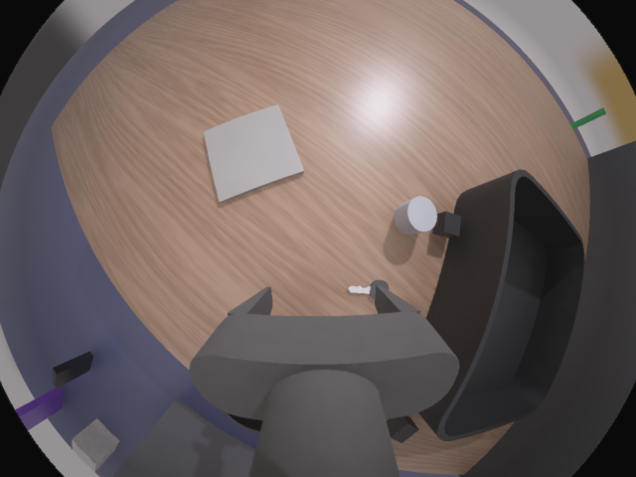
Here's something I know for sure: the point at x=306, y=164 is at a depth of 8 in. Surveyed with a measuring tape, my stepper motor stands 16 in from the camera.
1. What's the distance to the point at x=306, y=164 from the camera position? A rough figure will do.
8 in
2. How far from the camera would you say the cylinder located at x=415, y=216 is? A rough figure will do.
7 in
